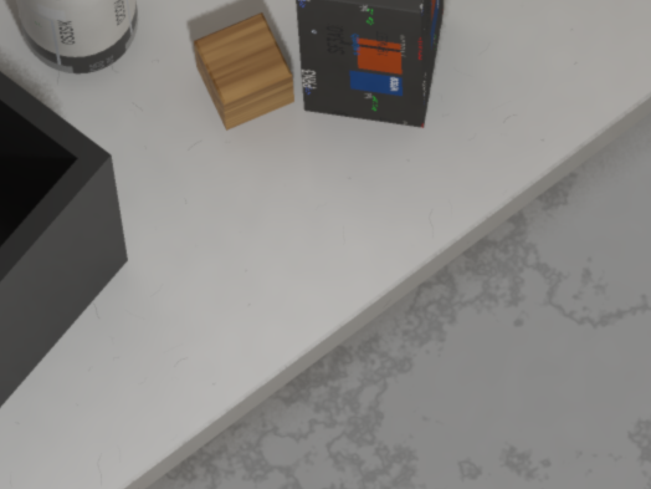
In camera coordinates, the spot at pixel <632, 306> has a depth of 4.31m.
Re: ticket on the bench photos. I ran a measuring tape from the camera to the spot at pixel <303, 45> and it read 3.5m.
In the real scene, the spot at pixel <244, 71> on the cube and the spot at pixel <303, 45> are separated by 0.07m, point to point.
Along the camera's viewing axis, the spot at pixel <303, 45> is 3.5m out.
